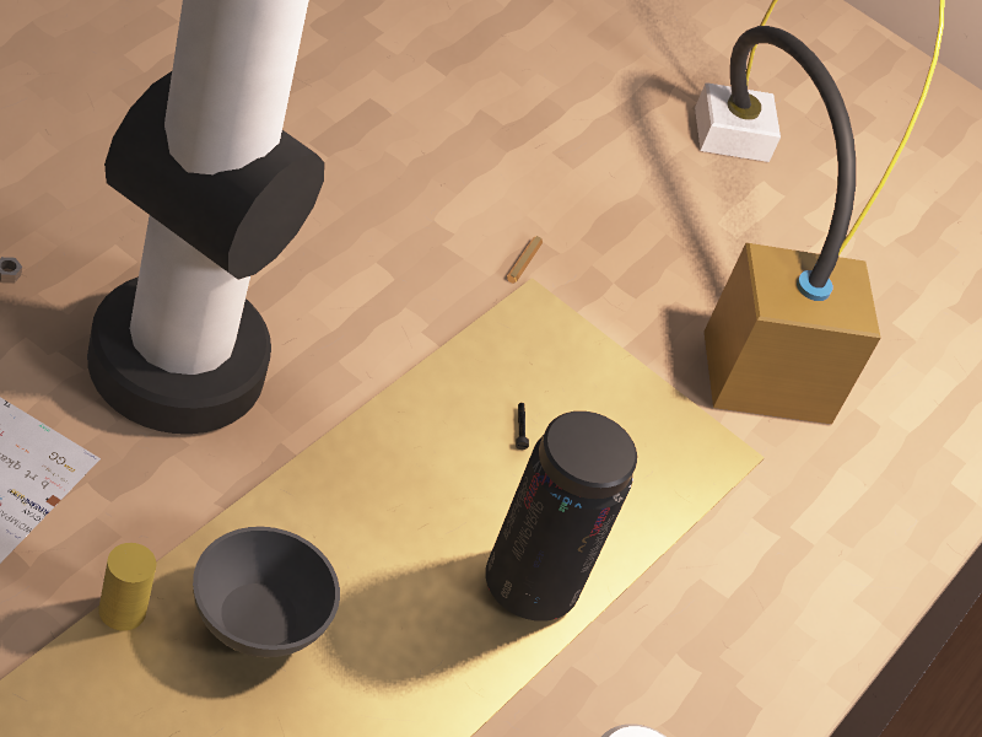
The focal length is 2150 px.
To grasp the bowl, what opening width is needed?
Around 0.09 metres

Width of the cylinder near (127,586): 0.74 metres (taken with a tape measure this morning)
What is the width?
Roughly 0.03 metres. The 0.74 metres figure must have the wrong number or unit.

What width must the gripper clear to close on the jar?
Around 0.06 metres

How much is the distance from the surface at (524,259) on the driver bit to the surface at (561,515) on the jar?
Around 0.34 metres

